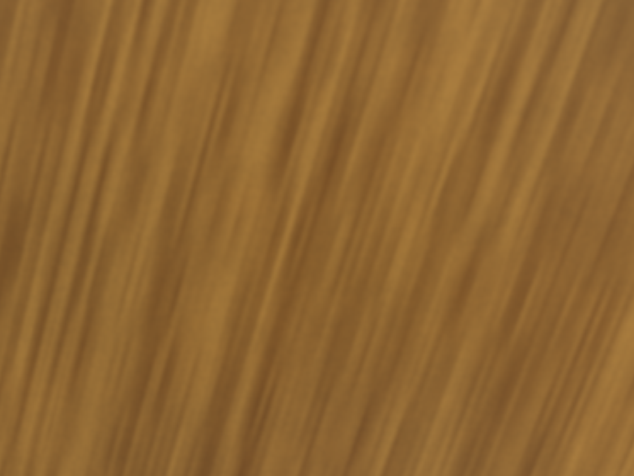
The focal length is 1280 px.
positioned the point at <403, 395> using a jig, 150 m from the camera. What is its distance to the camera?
That 150 m doesn't fit this picture. I'd estimate 154 millimetres.

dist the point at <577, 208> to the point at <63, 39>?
Approx. 61 millimetres

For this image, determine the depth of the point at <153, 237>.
Approx. 149 millimetres

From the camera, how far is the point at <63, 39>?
Approx. 142 millimetres

